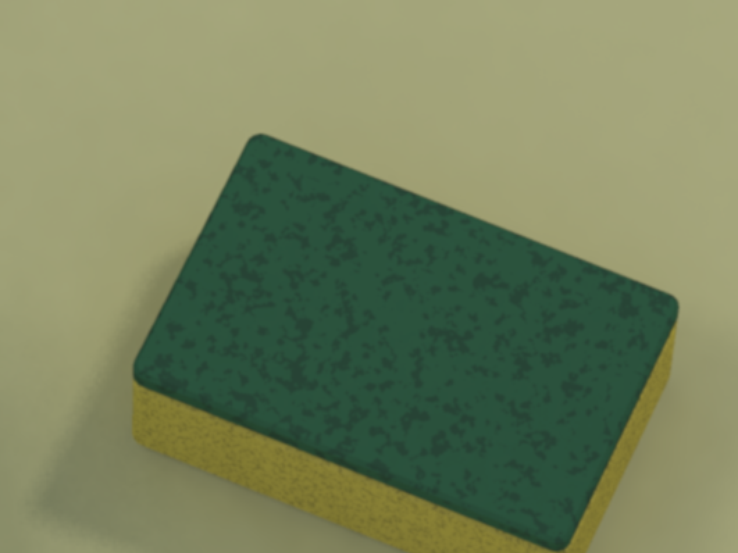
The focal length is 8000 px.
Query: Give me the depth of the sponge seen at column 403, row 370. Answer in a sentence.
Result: The z-distance from the camera to the sponge seen at column 403, row 370 is 1.79m.
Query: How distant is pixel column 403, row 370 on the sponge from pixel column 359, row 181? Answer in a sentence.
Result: Going straight from pixel column 403, row 370 on the sponge to pixel column 359, row 181 covers 0.05m.
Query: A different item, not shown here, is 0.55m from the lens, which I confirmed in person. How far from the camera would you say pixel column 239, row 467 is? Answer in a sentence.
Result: The distance from the camera to pixel column 239, row 467 is 1.81m.
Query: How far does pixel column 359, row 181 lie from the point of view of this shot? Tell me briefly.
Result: Pixel column 359, row 181 is at a depth of 1.81m.
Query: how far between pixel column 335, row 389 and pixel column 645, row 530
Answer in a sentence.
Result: Measured in 3D, the distance from pixel column 335, row 389 to pixel column 645, row 530 is 0.08m.
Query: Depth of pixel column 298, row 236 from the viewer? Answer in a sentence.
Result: Relative to the camera, pixel column 298, row 236 sits at a depth of 1.81m.
